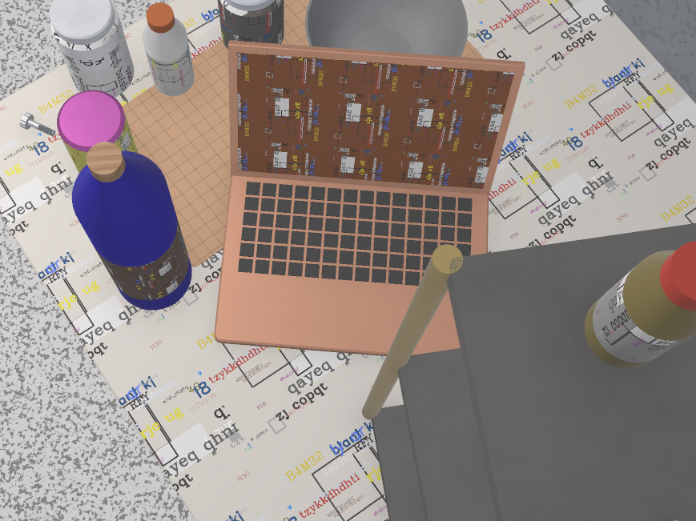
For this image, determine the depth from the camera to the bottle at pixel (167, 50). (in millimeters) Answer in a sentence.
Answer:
The scene depth at the bottle at pixel (167, 50) is 1059mm.
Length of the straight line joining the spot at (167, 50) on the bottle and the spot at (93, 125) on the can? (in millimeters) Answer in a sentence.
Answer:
Going straight from the spot at (167, 50) on the bottle to the spot at (93, 125) on the can covers 124mm.
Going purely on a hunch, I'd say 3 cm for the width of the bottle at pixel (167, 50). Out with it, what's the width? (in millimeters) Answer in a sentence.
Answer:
In reality, the bottle at pixel (167, 50) is 48mm wide.
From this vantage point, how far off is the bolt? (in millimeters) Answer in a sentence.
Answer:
The distance between the lens and the bolt is 1129mm.
